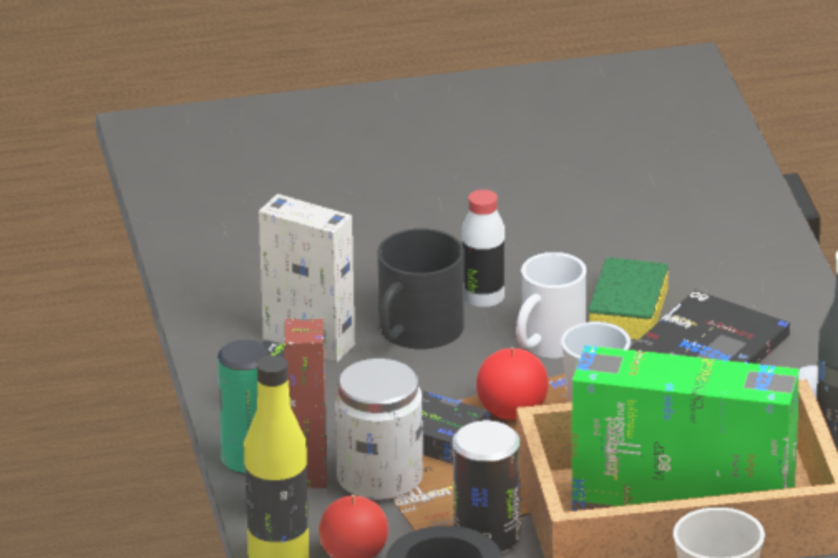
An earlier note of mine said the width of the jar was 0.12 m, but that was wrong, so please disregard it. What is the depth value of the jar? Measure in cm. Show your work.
Real span ≈ 8.5 cm
Opposite edges: (335, 430), (420, 428)
Span in pixels = √((420 − 335)² + (430 − 428)²) = 85 px
Focal length ≈ 5150 px
Depth = focal length × real span / span in pixels = 5150 × 8.5 / 85 = 515.0 cm
